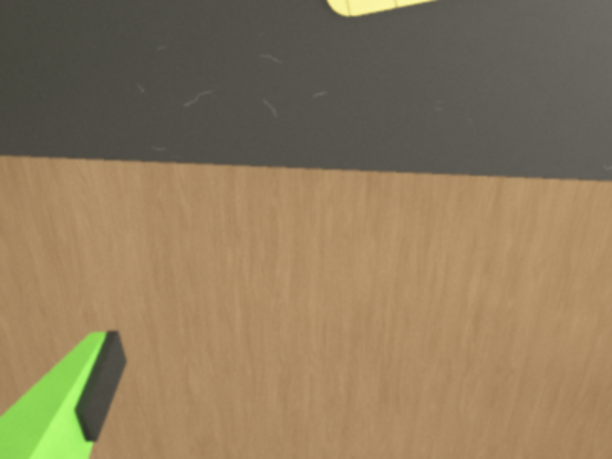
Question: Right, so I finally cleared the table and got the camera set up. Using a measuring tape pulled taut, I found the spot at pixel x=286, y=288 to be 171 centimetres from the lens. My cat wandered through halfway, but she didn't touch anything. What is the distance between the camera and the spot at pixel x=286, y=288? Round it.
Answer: That's 171 centimetres.

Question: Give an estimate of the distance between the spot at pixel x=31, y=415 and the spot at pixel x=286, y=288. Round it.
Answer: I get 160 centimetres.

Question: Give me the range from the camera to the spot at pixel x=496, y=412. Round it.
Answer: The camera is 194 centimetres from the spot at pixel x=496, y=412.

